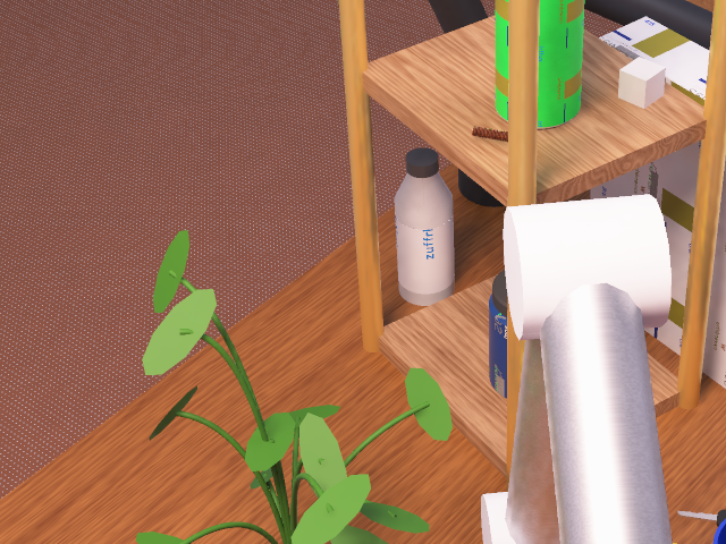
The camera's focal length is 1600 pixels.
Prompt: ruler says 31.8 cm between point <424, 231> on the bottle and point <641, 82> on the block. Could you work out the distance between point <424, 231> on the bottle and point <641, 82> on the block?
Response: 31.8 cm.

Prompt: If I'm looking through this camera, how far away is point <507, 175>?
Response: About 117.4 cm.

